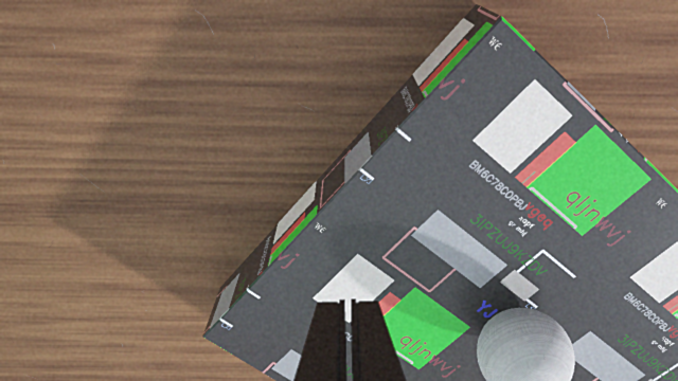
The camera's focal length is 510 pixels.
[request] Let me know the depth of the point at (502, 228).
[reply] 8.6 in
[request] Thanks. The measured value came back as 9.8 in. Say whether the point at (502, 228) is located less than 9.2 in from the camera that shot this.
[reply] no
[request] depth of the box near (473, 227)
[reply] 9.8 in
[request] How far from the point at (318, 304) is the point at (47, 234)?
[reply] 10 in
